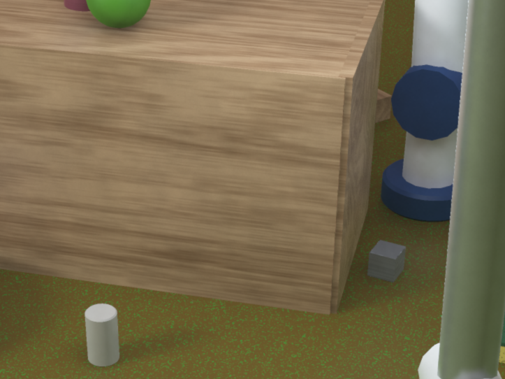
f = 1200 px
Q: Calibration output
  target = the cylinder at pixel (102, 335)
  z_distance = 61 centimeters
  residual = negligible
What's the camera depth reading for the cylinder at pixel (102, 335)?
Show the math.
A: Distance from the camera = 61.0 cm (as stated)
No estimate is needed, so the answer is 61.0 cm.
